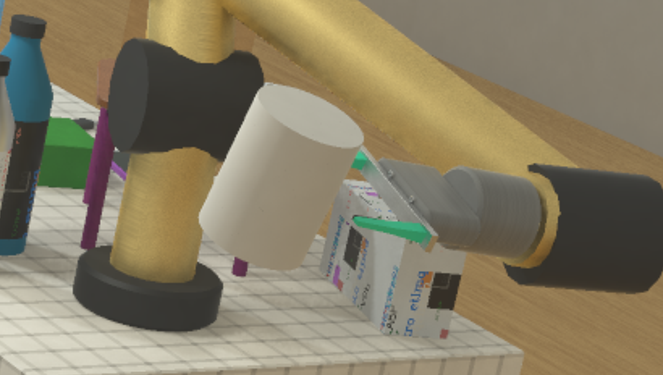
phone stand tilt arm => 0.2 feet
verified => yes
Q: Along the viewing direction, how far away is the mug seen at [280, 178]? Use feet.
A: 5.6 feet.
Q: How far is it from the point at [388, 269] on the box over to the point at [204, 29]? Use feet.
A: 1 foot.
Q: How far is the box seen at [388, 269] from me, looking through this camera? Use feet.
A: 7.1 feet.
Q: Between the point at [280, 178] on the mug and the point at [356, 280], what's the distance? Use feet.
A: 1.7 feet.
